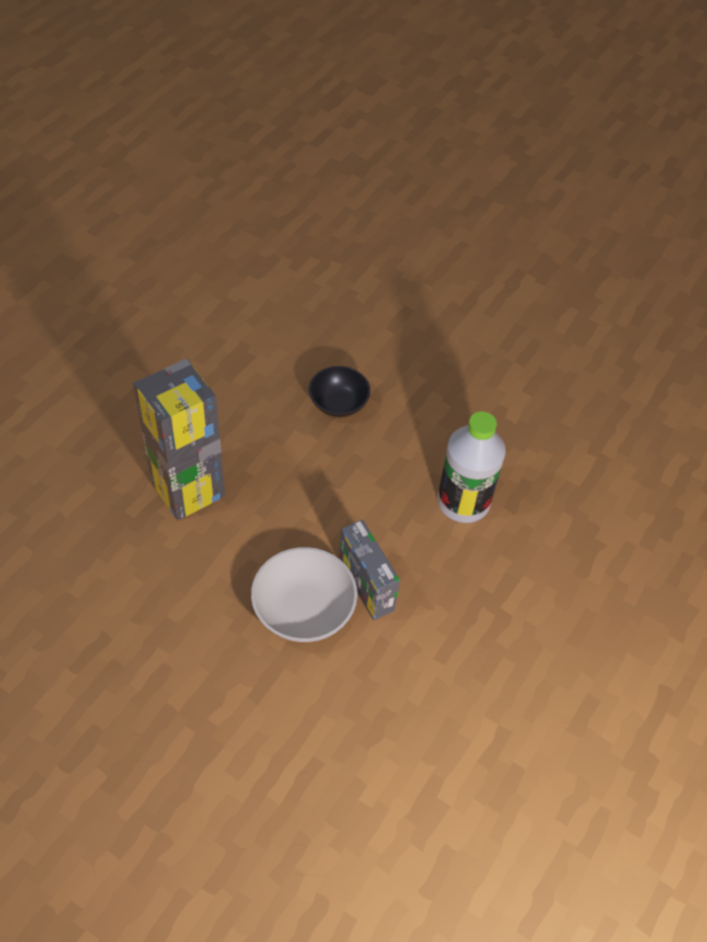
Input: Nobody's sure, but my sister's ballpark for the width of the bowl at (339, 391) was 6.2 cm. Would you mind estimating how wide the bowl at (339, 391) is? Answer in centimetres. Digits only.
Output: 7.5
